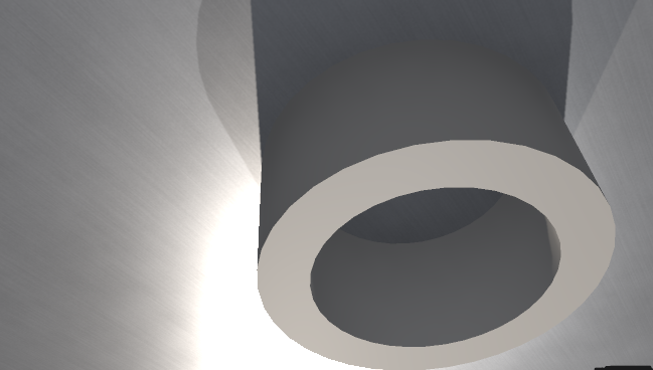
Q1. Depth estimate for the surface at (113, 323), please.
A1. 27.2 cm

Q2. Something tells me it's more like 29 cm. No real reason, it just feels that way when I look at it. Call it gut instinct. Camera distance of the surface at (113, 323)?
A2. 27.2 cm

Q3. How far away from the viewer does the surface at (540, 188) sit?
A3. 16 cm

